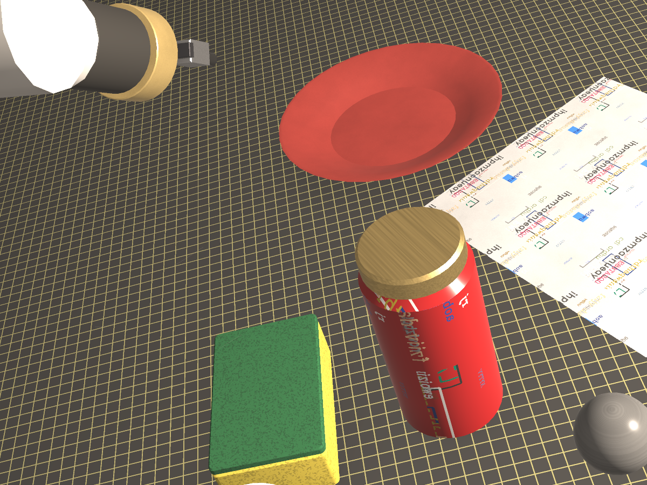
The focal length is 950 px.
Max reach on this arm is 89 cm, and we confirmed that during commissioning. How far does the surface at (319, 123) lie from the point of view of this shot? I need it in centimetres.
It's roughly 84.4 cm from the lens.
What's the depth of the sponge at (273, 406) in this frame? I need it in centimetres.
Close to 58.2 cm.
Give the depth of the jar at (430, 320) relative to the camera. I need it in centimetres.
Depth: 50.2 cm.
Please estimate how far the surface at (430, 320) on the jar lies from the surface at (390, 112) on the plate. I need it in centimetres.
Straight line: 37 cm.
